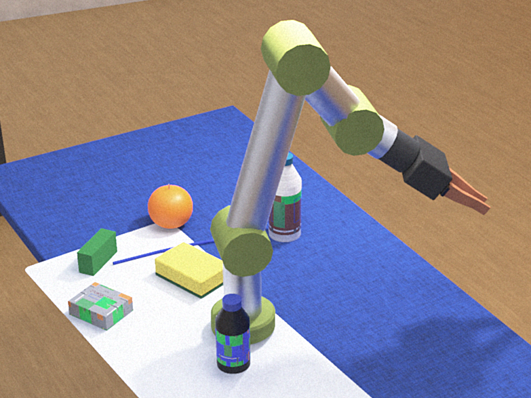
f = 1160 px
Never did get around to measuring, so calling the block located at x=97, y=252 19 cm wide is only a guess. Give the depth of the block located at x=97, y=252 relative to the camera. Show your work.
Actual size ≈ 5.2 cm
Edge pixels: (87, 242), (107, 262)
Size in the image = sqrt((107 - 87)^2 + (262 - 242)^2) = 28 px
Distance from the camera = focal length * actual size / size in the image = 1160 * 5.2 / 28 = 215.4 cm
